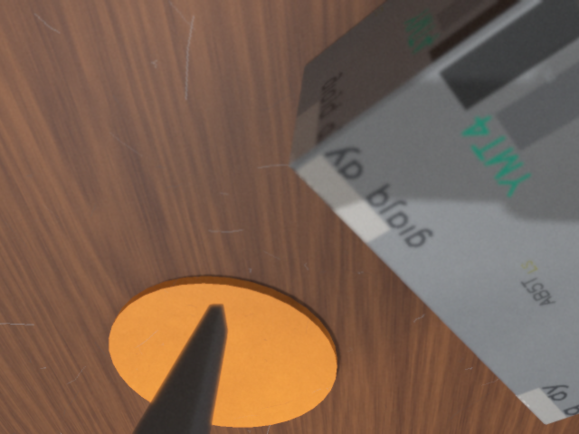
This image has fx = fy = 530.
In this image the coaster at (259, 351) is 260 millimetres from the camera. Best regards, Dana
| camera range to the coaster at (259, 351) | 260 millimetres |
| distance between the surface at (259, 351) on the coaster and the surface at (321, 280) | 54 millimetres |
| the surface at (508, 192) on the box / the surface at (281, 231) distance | 111 millimetres |
